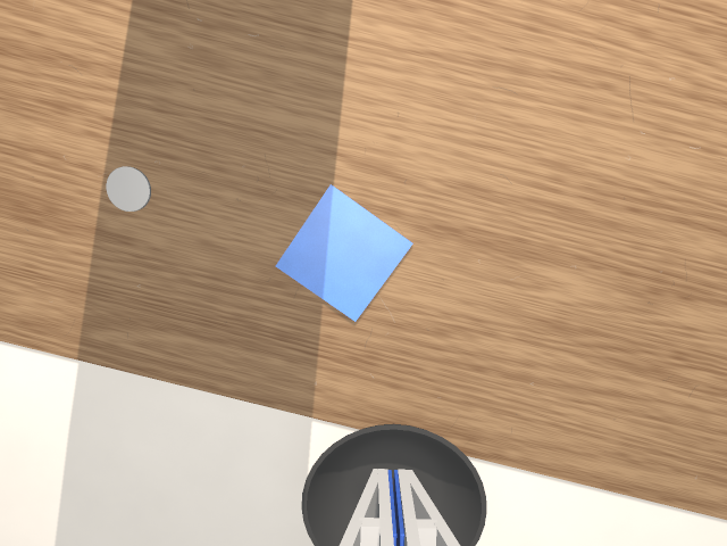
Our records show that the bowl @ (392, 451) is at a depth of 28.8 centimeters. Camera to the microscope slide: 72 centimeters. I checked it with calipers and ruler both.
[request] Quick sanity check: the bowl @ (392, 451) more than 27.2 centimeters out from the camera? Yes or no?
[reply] Yes.
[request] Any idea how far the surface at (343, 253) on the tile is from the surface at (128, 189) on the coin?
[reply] Around 13.9 centimeters.
